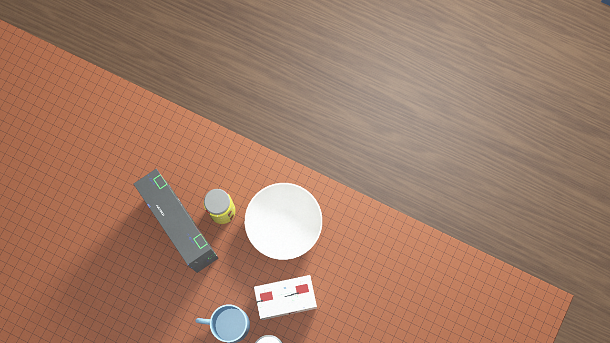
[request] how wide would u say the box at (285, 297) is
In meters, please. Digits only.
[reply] 0.07
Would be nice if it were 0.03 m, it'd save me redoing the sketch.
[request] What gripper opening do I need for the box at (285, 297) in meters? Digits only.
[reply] 0.07
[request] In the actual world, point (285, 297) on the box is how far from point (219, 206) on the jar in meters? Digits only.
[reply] 0.25
